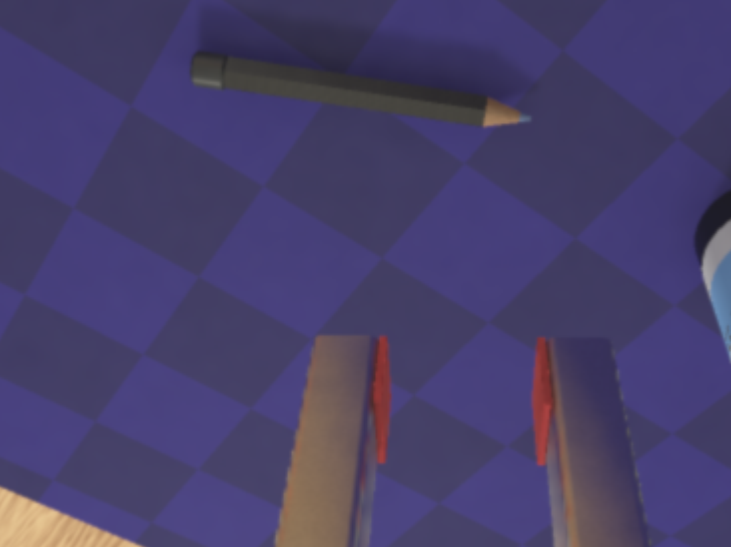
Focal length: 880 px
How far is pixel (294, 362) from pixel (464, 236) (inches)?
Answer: around 3.6 inches
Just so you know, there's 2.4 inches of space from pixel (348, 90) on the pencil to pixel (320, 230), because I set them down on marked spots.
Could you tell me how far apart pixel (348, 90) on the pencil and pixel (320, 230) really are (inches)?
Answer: 2.4 inches
